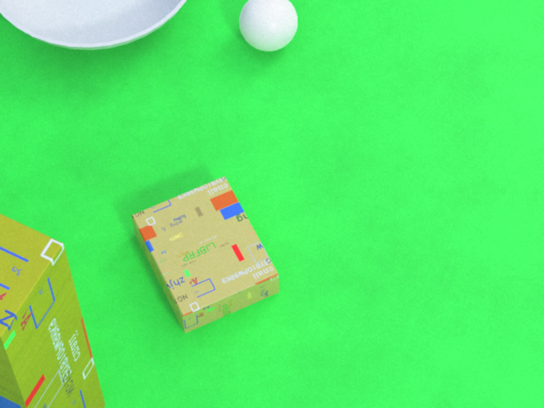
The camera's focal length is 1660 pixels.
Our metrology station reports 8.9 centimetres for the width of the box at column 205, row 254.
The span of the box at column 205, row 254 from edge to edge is 8.9 centimetres.
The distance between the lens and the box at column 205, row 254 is 136.3 centimetres.
